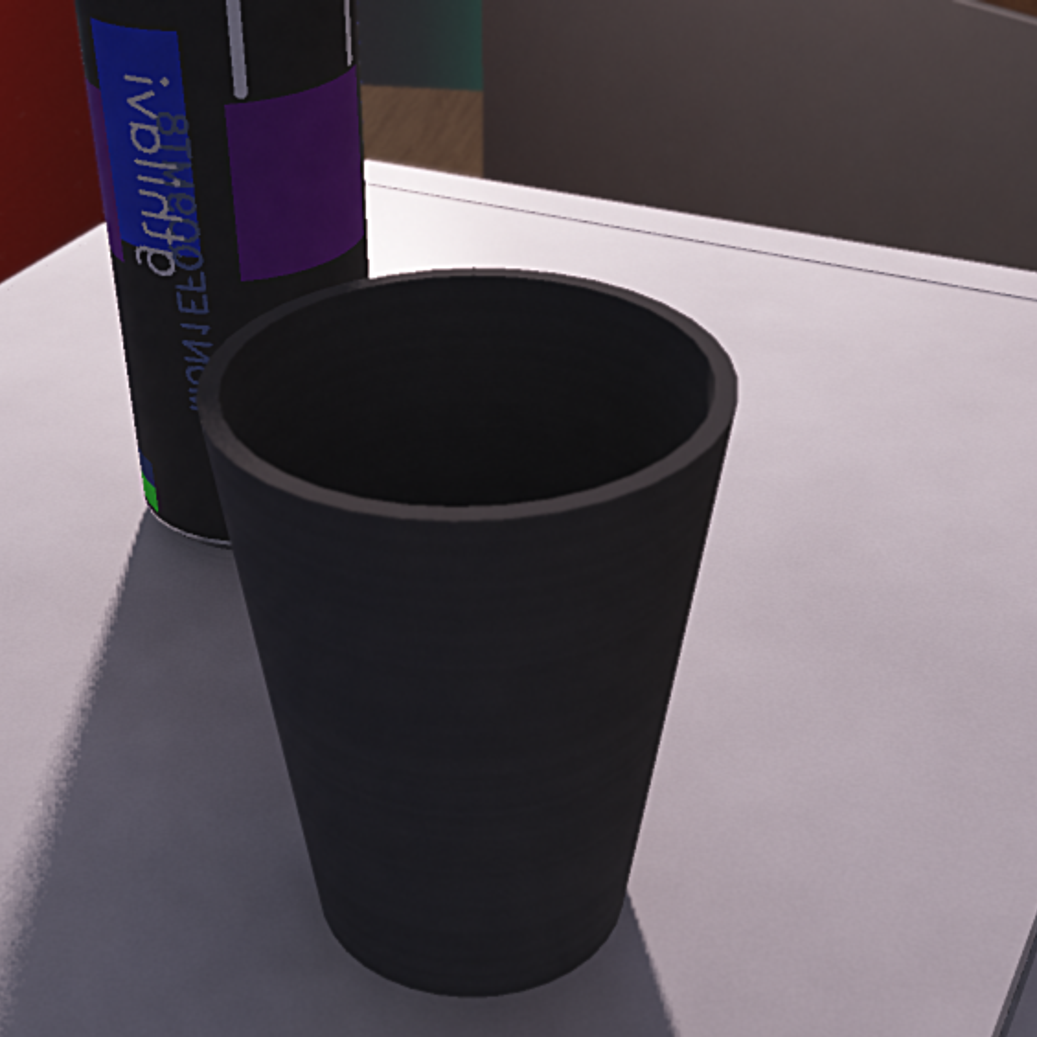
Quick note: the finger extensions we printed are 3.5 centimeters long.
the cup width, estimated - 6.2 centimeters
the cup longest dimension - 10.7 centimeters
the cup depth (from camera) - 21.2 centimeters
